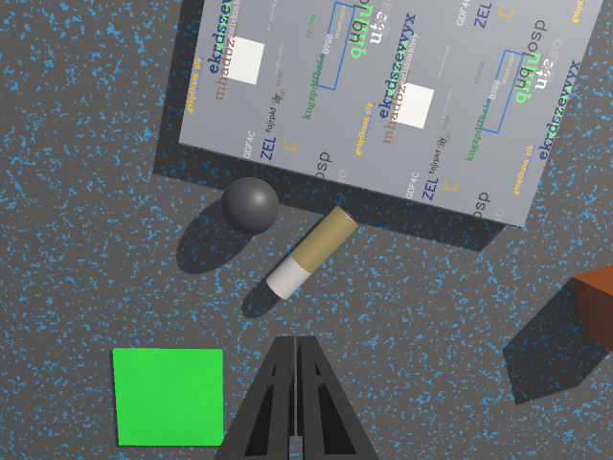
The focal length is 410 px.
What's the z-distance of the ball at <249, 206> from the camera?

22.6 centimetres

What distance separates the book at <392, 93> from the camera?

23.3 centimetres

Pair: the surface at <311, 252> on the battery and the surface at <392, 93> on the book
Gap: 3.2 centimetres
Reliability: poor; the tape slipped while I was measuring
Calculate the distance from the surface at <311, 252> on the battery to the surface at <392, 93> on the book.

10.2 centimetres

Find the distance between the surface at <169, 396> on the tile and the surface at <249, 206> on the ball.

15.1 centimetres

